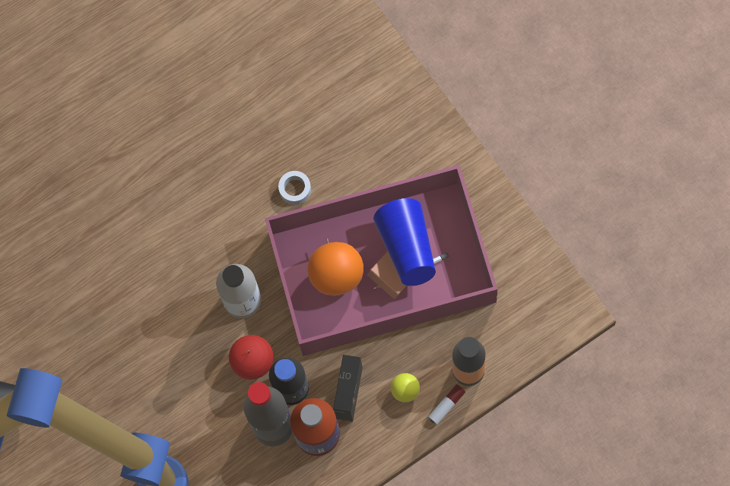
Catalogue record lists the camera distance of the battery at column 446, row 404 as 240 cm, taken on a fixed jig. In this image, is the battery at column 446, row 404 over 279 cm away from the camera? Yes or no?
No
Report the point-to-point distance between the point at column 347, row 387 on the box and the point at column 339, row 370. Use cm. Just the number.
6
